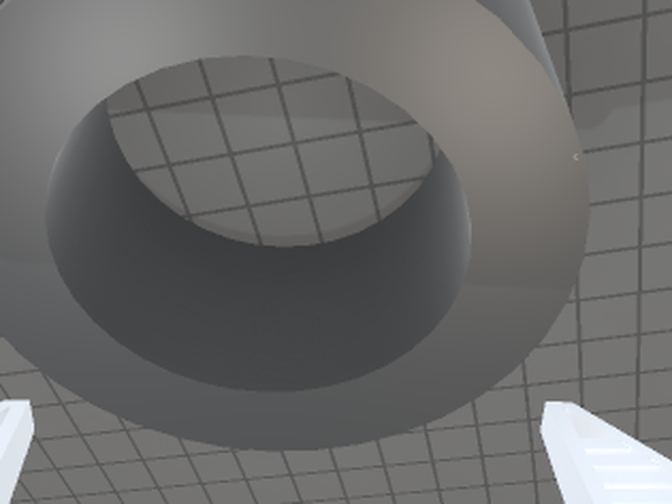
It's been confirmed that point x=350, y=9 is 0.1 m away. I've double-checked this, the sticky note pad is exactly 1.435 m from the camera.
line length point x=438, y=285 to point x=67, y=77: 0.064 m.
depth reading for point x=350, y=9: 0.1 m.
